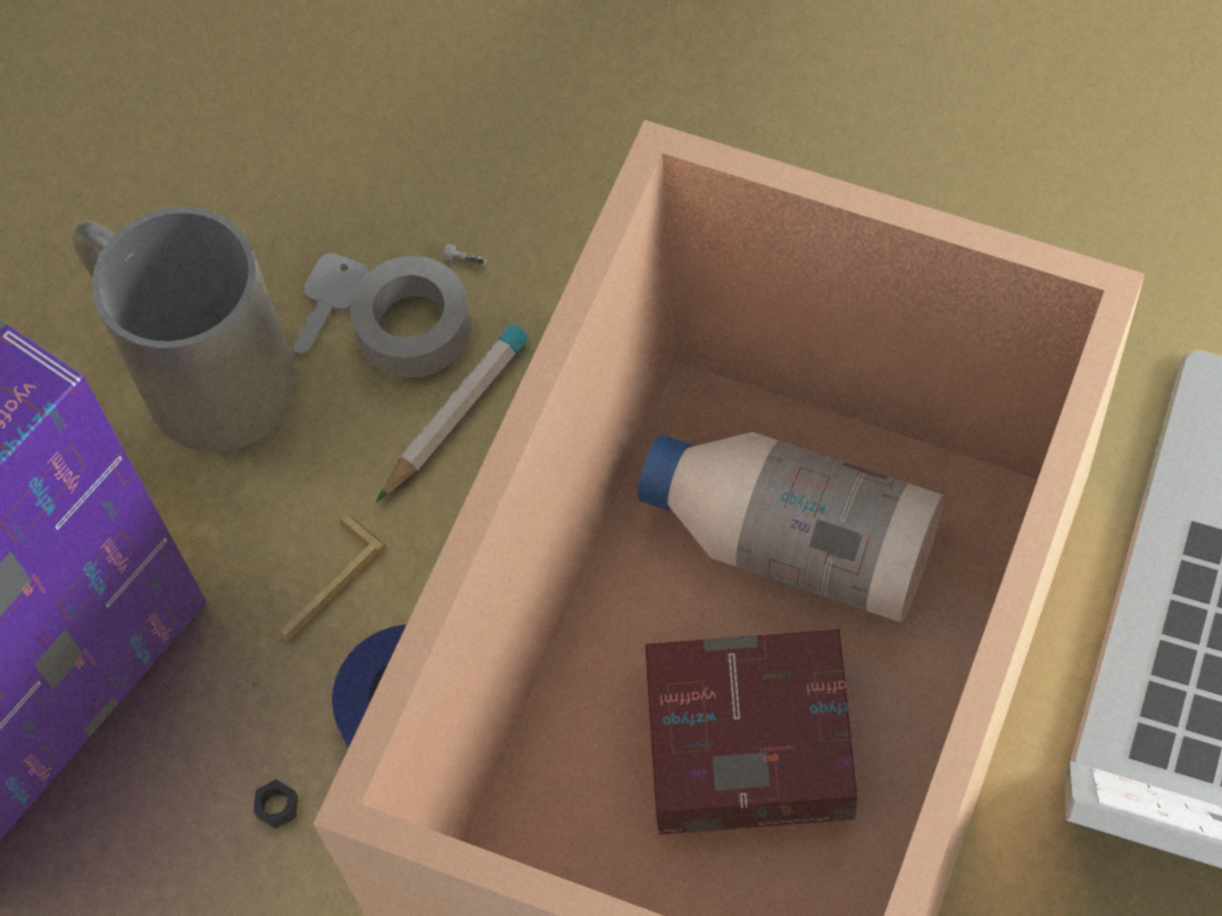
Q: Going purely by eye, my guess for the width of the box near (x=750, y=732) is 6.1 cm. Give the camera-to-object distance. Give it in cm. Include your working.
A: Actual span ≈ 8.0 cm
Edge pixels: (651, 739), (849, 724)
Apparent span = √((849 − 651)² + (739 − 724)²) = 199 px
Focal length ≈ 2360 px
Depth = focal length × actual span / apparent span = 2360 × 8.0 / 199 = 94.9 cm
